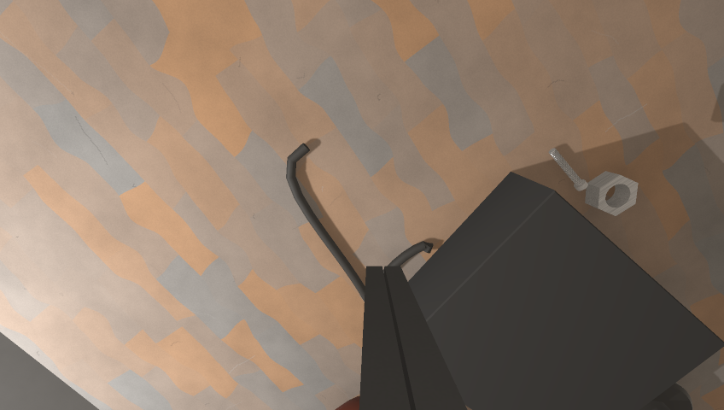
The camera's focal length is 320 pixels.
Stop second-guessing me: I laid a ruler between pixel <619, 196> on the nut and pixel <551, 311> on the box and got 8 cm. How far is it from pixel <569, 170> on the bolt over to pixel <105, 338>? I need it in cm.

30 cm

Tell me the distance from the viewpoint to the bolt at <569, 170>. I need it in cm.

17 cm

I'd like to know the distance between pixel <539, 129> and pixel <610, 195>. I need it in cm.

6 cm

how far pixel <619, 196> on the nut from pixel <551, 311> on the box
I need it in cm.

8 cm

